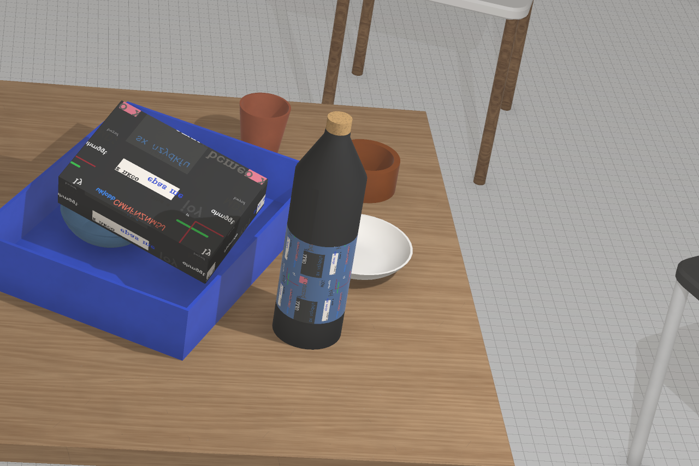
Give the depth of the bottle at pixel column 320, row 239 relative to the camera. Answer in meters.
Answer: 2.48 m.
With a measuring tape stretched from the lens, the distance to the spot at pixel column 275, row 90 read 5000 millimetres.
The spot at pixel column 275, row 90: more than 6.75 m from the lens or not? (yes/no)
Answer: no
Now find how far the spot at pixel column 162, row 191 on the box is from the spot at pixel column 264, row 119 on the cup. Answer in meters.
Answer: It comes to 0.3 m.
